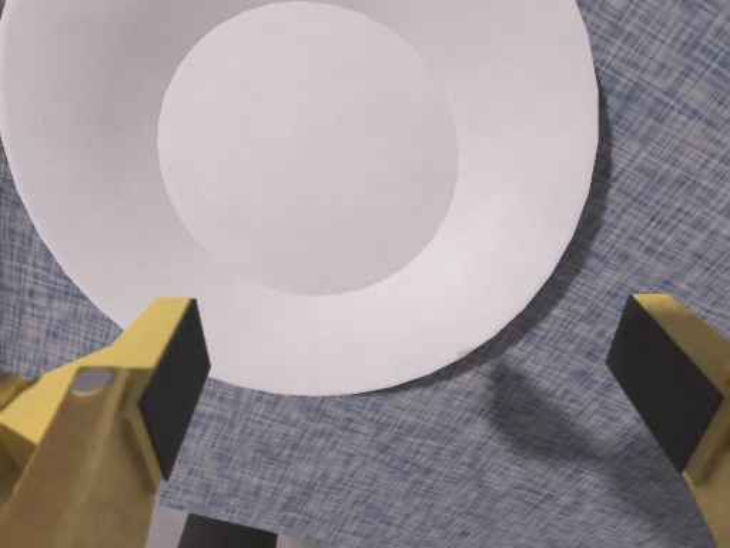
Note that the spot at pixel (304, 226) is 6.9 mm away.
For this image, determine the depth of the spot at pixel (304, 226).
That 6.9 mm doesn't fit this picture. I'd estimate 194 mm.
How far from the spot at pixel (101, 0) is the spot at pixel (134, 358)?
~129 mm.
